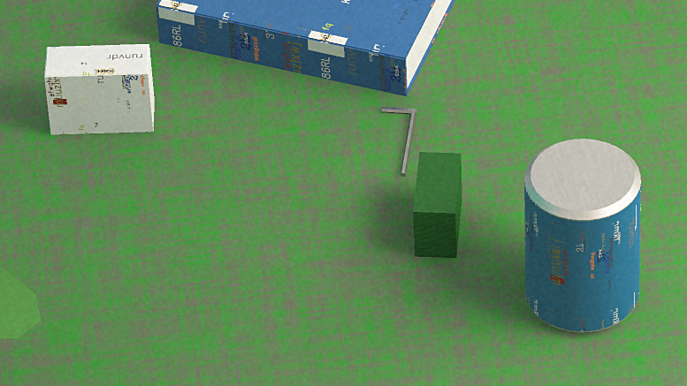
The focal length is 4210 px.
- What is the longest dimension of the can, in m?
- 0.13 m
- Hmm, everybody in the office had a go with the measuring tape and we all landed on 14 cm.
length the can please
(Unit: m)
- 0.14 m
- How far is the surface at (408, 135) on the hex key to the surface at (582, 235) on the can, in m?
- 0.26 m
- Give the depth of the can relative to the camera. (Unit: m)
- 2.95 m
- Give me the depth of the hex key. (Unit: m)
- 3.17 m
